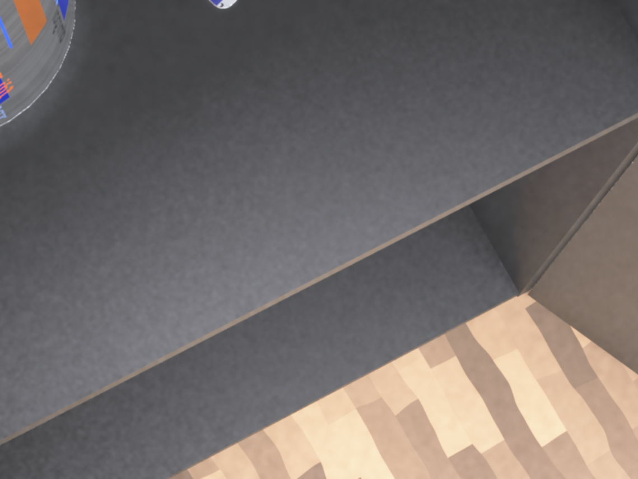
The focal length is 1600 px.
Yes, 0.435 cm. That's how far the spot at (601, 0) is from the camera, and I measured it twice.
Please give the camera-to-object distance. I think there's been a mix-up: it looks like 0.435m, not 0.435 cm.
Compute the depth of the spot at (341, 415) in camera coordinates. 0.673m.
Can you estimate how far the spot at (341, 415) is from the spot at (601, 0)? 0.284m.
